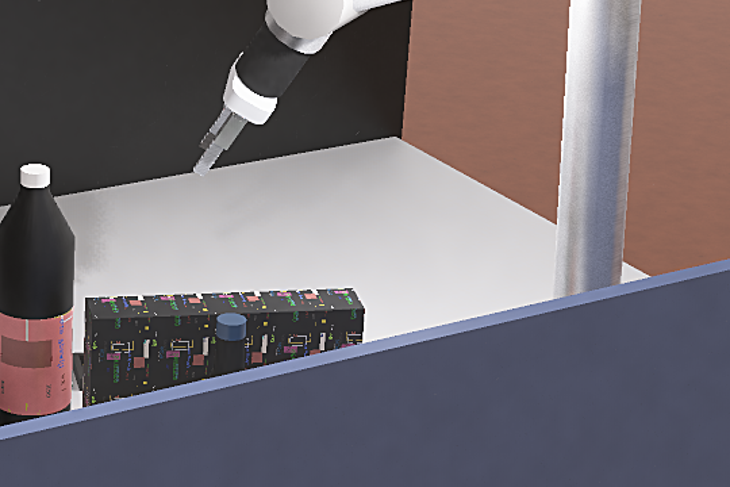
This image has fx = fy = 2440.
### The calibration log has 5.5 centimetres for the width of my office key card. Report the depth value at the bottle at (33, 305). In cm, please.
260

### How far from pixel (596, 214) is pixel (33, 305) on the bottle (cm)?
62

